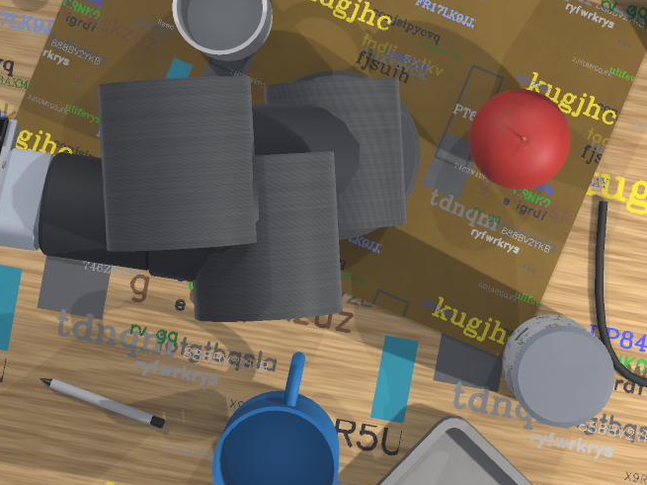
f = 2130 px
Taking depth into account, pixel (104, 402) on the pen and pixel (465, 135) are 0.35 m apart.
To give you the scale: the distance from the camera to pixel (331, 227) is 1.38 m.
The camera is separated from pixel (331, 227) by 1.38 m.
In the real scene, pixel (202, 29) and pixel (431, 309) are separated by 0.28 m, point to point.
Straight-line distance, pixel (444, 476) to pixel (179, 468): 0.2 m.
